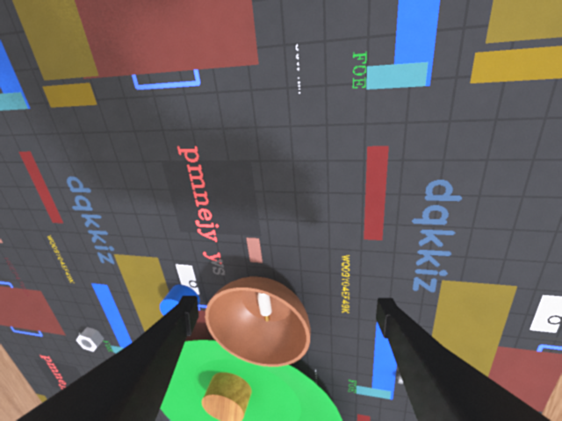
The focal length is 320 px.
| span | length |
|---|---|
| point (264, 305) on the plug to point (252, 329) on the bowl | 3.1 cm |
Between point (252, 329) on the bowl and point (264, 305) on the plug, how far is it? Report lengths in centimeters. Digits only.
3.1
